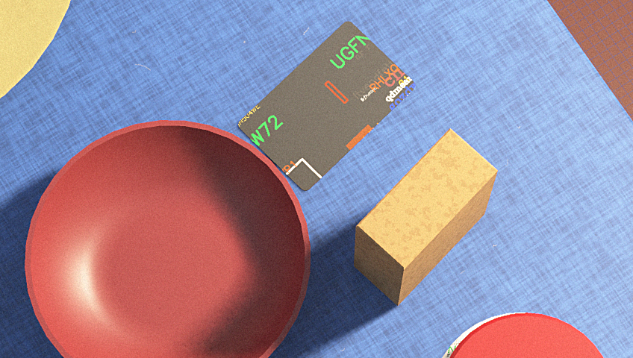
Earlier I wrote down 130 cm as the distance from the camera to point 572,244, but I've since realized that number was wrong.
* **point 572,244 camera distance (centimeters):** 114.3
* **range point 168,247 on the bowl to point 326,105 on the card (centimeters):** 11.7
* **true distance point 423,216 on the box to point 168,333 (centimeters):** 16.5
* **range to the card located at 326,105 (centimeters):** 116.3
